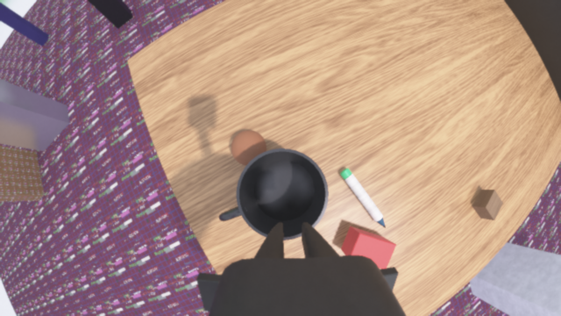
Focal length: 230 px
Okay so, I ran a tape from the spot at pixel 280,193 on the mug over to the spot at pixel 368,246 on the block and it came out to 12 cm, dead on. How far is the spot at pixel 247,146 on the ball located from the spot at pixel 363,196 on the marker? 14.8 cm.
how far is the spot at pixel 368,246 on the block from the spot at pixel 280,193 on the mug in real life 12 cm.
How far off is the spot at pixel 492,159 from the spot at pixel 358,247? 28.3 cm.
